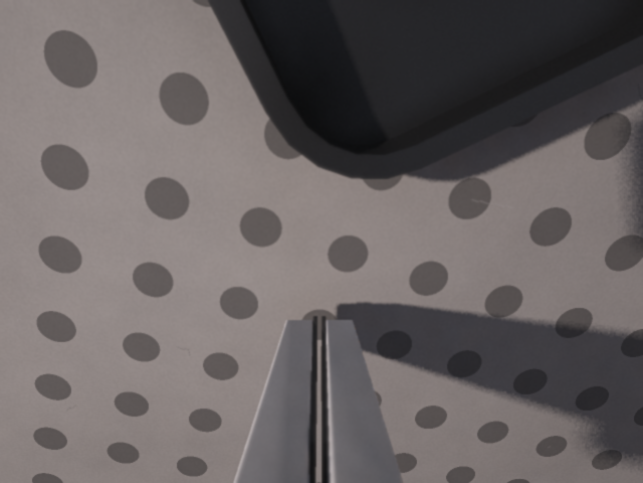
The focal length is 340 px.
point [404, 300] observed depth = 0.096 m.
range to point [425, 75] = 0.072 m.
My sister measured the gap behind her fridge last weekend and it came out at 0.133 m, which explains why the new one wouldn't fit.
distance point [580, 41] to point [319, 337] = 0.094 m.
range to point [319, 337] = 0.101 m.
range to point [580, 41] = 0.07 m.
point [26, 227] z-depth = 0.086 m.
